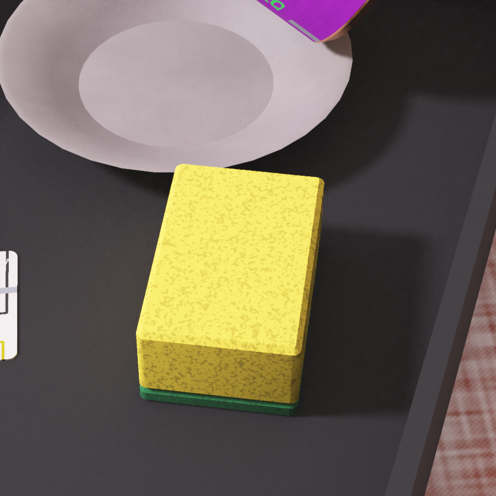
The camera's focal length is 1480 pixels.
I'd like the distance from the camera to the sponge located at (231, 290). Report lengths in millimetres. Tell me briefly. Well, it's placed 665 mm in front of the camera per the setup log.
665 mm, as you mentioned.
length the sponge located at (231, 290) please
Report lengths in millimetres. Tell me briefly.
119 mm end to end.
